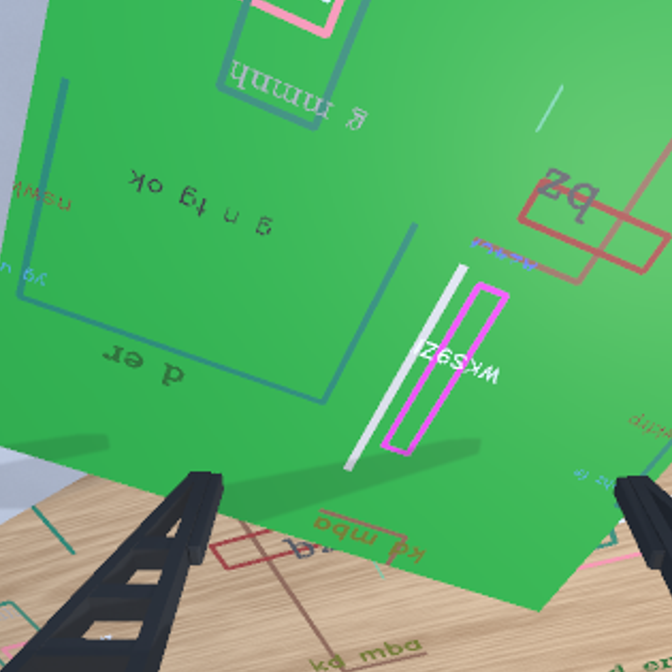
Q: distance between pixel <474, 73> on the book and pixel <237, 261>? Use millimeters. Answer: roughly 56 mm
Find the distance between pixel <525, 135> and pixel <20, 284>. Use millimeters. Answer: roughly 102 mm
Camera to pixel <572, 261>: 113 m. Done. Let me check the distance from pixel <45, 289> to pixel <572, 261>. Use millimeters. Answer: roughly 104 mm
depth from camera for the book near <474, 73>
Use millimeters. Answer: roughly 95 mm
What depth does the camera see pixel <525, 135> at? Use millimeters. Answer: roughly 100 mm
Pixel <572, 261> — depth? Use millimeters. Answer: 113 m can't be right. It looks like about 113 mm.
